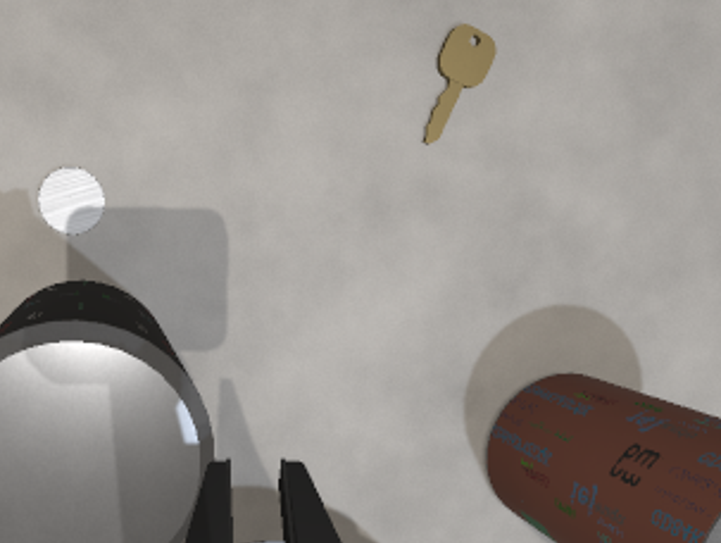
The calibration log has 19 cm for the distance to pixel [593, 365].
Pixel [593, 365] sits 19 cm from the camera.
